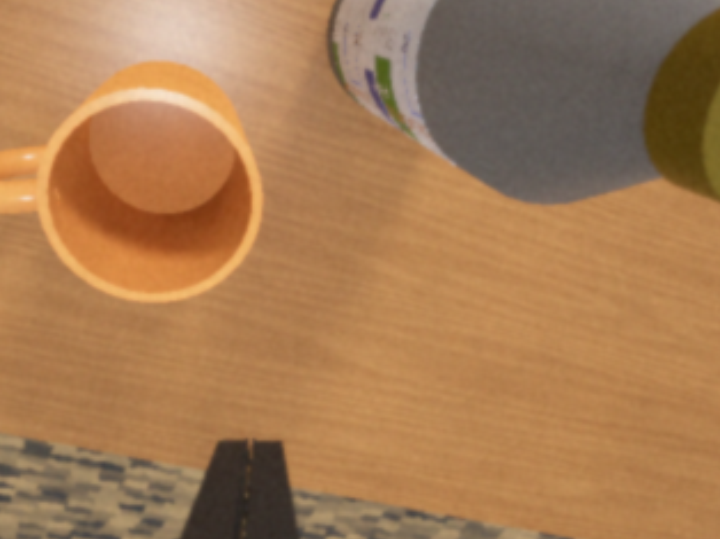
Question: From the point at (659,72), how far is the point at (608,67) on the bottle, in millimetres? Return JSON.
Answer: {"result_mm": 12}

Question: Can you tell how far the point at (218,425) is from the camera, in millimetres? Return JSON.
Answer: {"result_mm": 317}

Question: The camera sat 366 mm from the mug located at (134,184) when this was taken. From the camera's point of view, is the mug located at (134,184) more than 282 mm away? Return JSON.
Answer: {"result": true}

